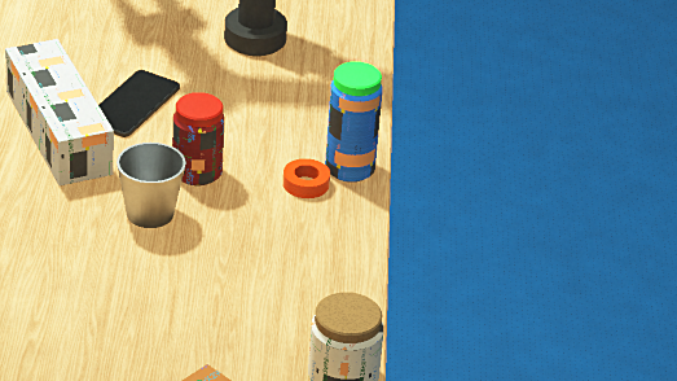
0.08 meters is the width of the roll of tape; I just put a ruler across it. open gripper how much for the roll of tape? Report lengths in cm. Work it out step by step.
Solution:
Actual size = 8.0 cm (your figure)
Answer: 8.0 cm
